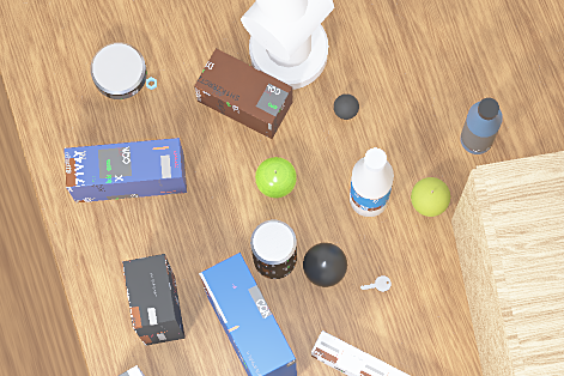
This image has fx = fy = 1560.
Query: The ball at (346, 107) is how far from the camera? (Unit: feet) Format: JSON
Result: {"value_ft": 7.8}
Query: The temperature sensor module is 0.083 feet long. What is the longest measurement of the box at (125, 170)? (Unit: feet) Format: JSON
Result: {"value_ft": 0.6}
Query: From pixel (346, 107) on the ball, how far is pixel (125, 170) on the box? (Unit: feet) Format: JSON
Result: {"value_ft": 1.2}
